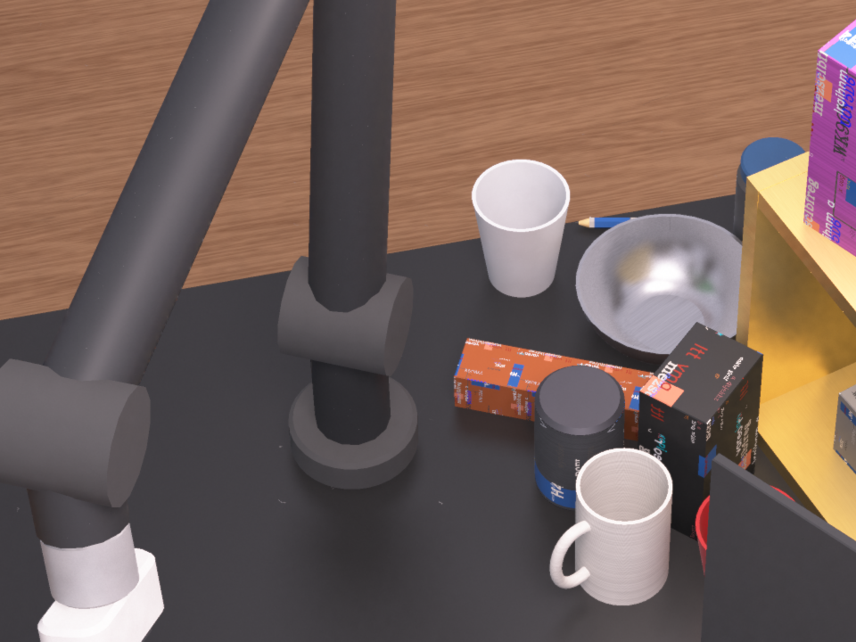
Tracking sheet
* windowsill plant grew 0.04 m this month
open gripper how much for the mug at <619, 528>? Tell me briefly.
Roughly 0.08 m.

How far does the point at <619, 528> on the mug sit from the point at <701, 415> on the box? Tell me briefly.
Roughly 0.11 m in a straight line.

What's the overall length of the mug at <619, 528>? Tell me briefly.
About 0.13 m.

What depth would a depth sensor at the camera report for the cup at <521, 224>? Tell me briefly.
Around 3.01 m.

